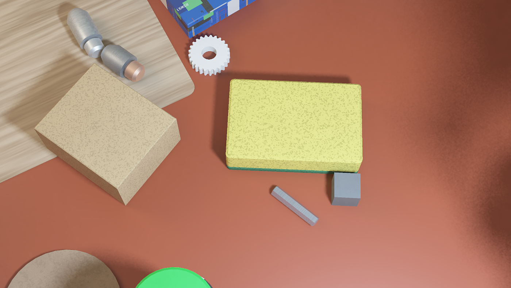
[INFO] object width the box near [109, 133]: 3.9 in
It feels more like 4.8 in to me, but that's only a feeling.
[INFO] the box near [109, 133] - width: 3.9 in
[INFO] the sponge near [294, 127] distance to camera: 23.9 in
